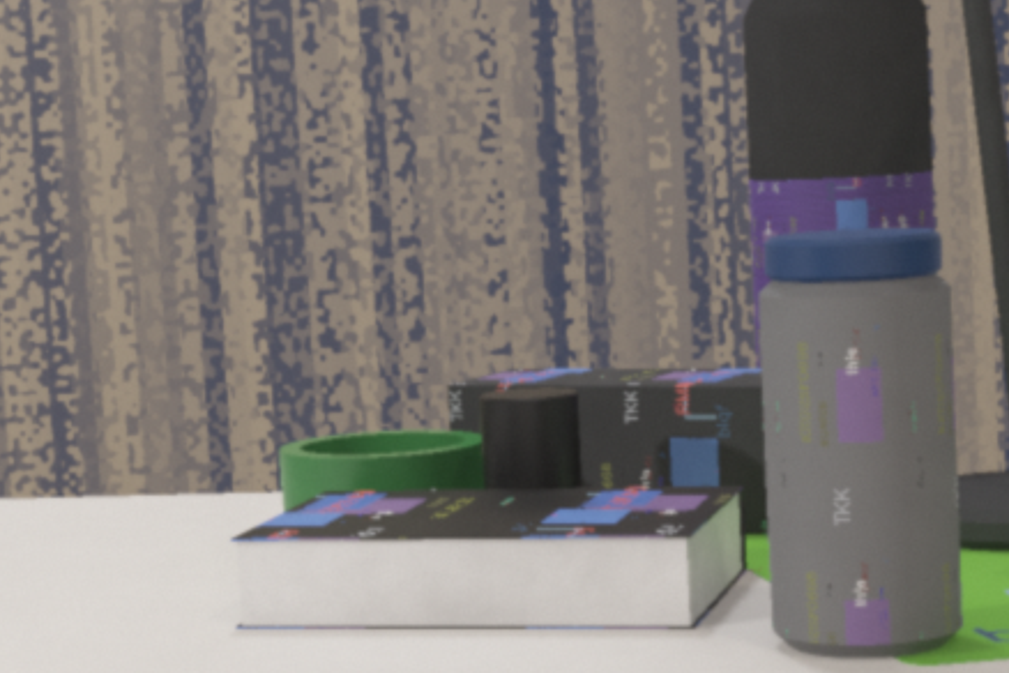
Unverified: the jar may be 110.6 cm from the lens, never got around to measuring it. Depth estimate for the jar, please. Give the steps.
Actual size: about 14.9 cm
Edge pixels: (852, 229), (869, 657)
Size in the image = sqrt((869 - 852)^2 + (657 - 229)^2) = 428 px
Focal length: about 2790 px
Depth = focal length * actual size / size in the image = 2790 * 14.9 / 428 = 97.1 cm
